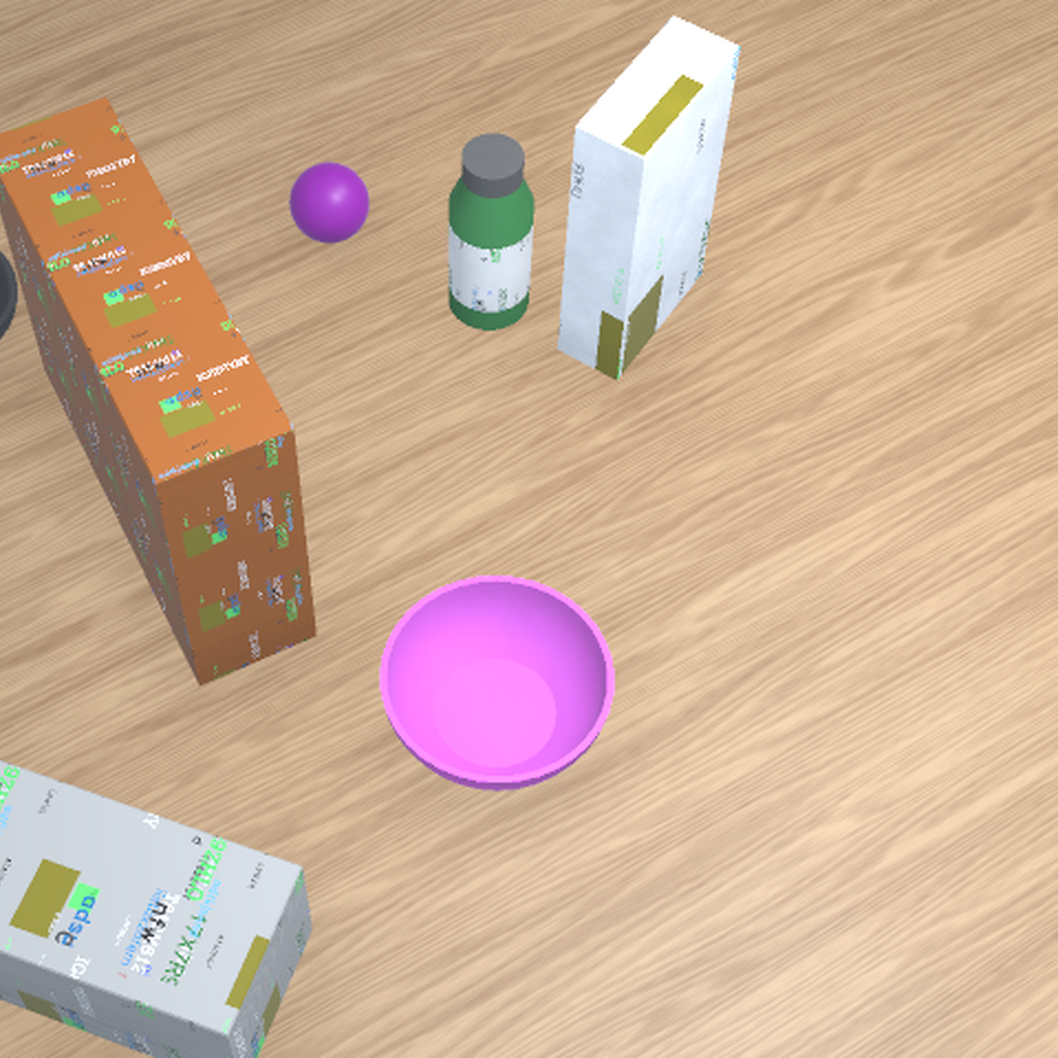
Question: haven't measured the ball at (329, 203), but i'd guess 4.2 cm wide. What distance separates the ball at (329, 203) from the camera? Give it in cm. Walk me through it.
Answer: True size: about 4.1 cm
Opposite edges: (289, 202), (369, 202)
Apparent size = 369 - 289 = 80 px
Focal length: about 1940 px
Depth = focal length * true size / apparent size = 1940 * 4.1 / 80 = 99.4 cm
